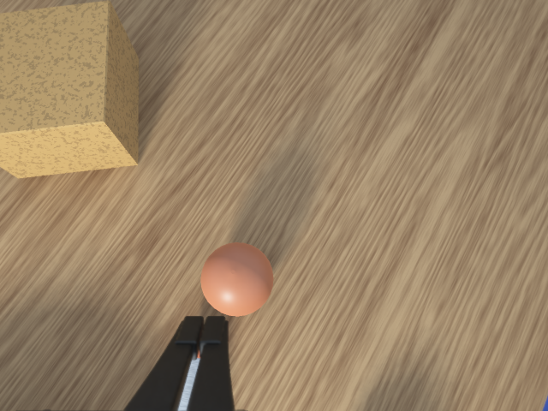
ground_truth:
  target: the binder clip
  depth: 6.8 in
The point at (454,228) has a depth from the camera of 9.8 in.
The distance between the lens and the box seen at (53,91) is 8.8 in.
